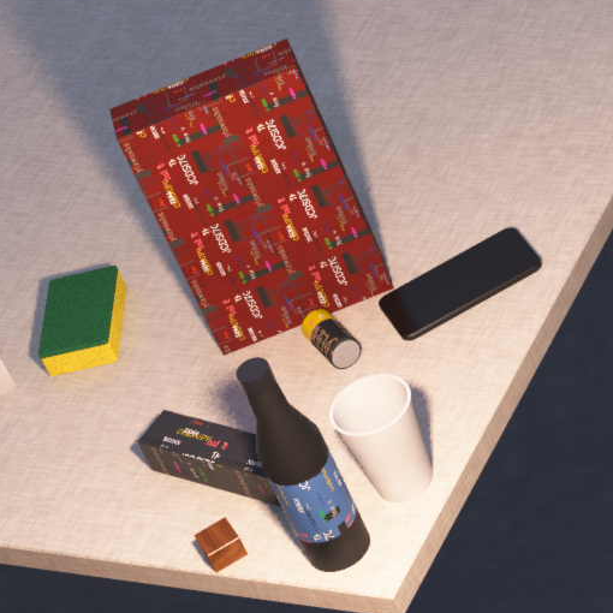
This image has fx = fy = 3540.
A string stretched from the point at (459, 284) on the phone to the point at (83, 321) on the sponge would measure 0.39 m.
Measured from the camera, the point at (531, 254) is 3.39 m away.
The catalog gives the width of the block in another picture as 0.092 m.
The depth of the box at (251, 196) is 3.34 m.
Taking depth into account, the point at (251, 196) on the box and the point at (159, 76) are 0.52 m apart.
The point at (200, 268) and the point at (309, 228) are 0.11 m apart.
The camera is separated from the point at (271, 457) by 3.09 m.
